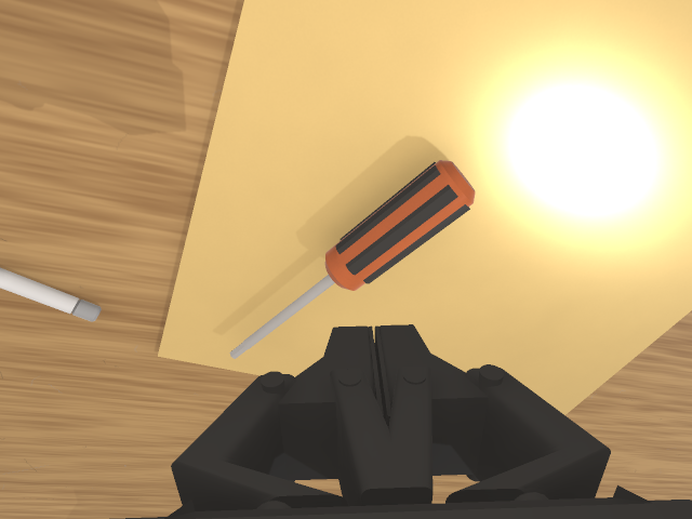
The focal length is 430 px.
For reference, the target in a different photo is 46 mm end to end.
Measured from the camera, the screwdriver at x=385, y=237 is 161 mm away.
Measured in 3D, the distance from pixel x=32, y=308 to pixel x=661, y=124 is 279 mm.
